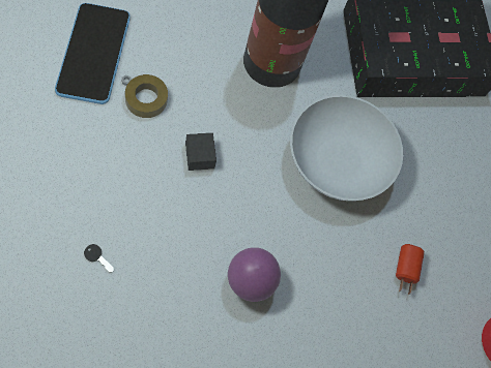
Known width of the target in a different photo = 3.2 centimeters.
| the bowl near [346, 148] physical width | 16 centimeters |
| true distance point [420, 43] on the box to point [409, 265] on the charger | 32 centimeters |
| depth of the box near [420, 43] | 108 centimeters |
